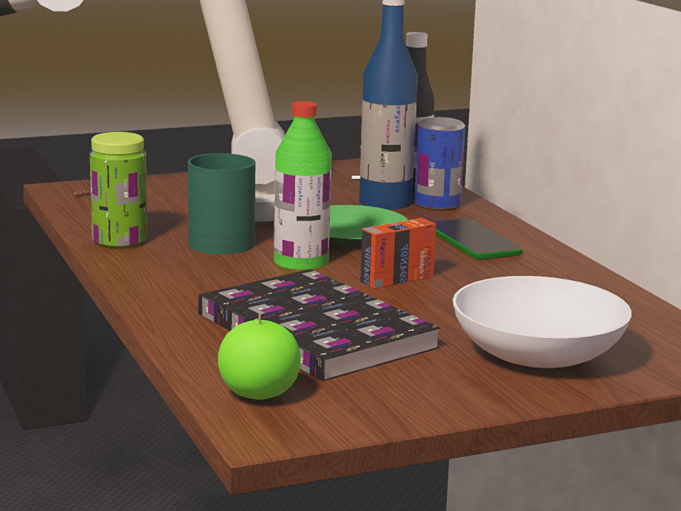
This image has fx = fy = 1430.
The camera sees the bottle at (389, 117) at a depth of 1.98 m.
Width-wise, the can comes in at 0.07 m.
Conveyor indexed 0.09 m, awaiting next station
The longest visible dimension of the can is 0.13 m.
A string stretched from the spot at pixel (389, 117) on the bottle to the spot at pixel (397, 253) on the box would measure 0.33 m.
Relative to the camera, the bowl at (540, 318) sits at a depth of 1.58 m.
